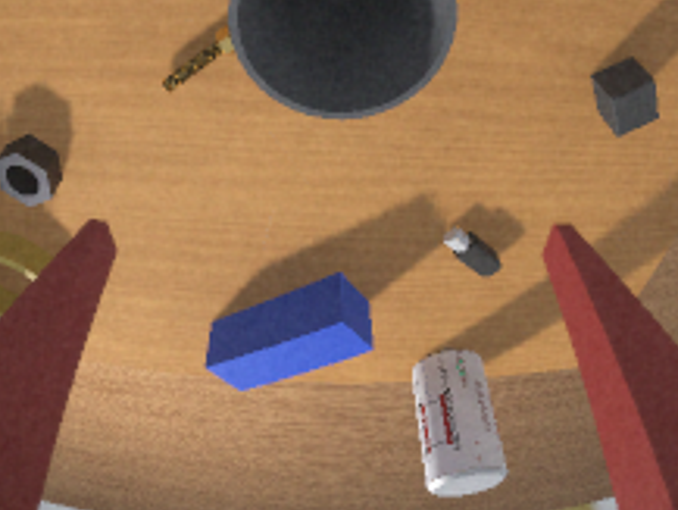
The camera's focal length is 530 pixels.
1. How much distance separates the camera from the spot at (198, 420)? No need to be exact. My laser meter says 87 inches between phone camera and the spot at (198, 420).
The range from the camera to the spot at (198, 420) is 87 inches.
